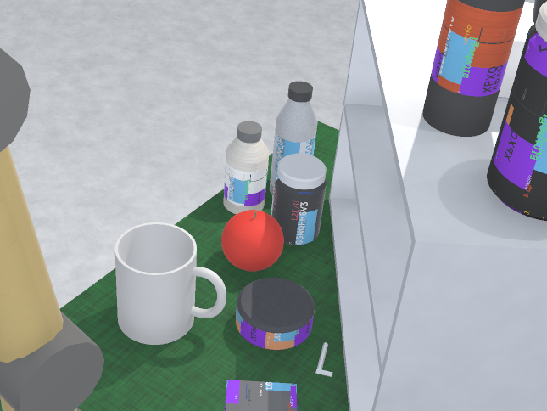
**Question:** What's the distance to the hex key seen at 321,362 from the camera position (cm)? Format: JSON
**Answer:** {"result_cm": 89.7}

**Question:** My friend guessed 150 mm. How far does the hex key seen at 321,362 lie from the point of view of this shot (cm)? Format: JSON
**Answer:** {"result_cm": 89.7}

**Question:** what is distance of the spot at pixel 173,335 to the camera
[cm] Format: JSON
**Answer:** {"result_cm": 90.5}

